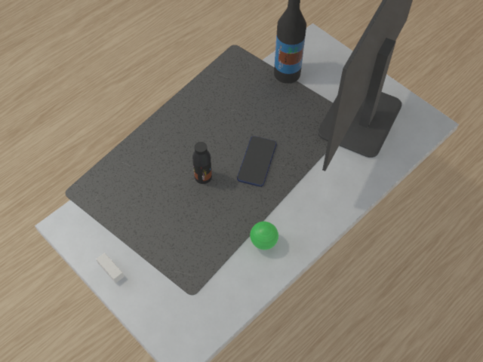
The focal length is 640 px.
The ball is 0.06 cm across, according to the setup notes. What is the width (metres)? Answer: I think there's been a mix-up: it looks like 0.06 metres, not 0.06 cm.
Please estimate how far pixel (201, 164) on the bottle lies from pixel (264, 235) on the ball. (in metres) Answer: 0.23 metres
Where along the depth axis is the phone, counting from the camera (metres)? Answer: 1.63 metres
